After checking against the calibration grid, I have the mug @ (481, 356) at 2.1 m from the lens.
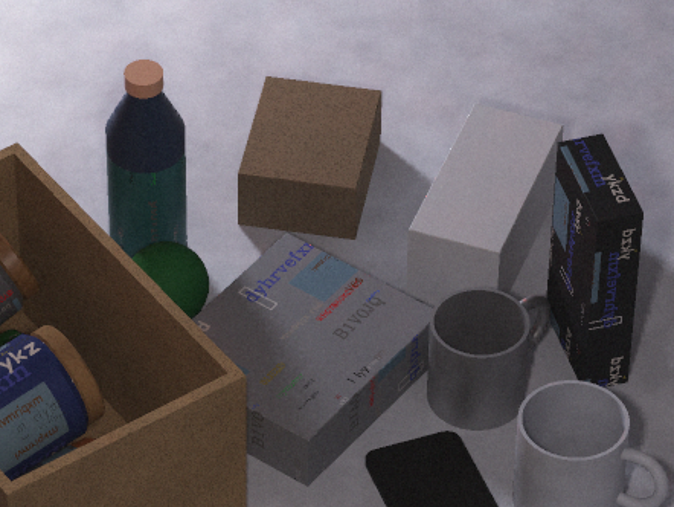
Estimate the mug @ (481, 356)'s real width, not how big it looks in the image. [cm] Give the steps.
Depth ≈ 210.0 cm (from the question)
Endpoints: (428, 352), (526, 365)
Size in the image = √((526 - 428)² + (365 - 352)²) = 99 px
Focal length ≈ 3930 px
Physical size = depth · size in the image / focal length = 210.0 · 99 / 3930 = 5.3 cm
